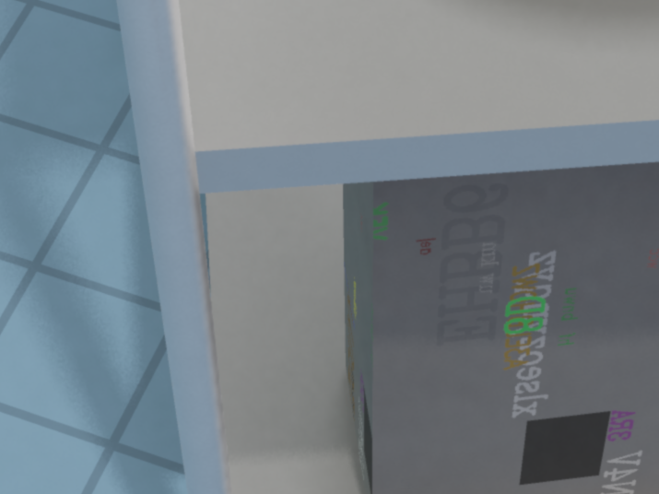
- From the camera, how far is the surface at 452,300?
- Approximately 55.9 cm.
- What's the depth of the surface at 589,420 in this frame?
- Estimated at 62 cm.
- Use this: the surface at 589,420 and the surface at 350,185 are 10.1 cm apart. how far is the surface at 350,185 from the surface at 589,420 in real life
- 10.1 cm
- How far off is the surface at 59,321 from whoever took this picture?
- That's 71.2 cm.
